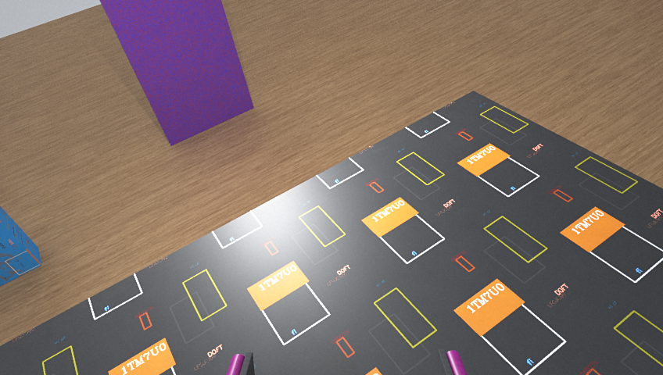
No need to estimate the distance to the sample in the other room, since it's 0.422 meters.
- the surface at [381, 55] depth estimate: 2.69 meters
